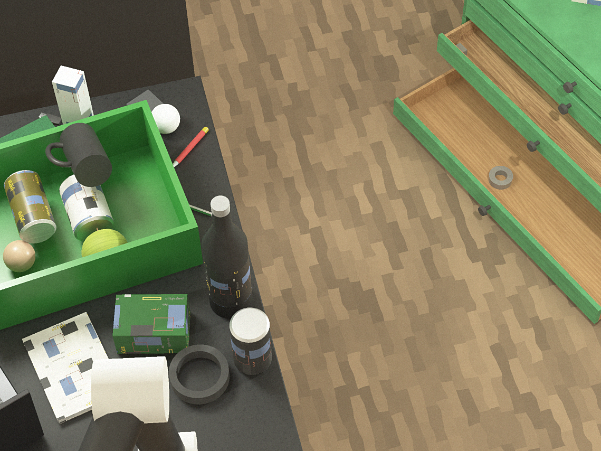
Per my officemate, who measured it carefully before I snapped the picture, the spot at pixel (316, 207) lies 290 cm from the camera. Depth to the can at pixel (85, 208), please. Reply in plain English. It's 203 cm away.
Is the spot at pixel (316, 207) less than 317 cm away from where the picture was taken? Yep
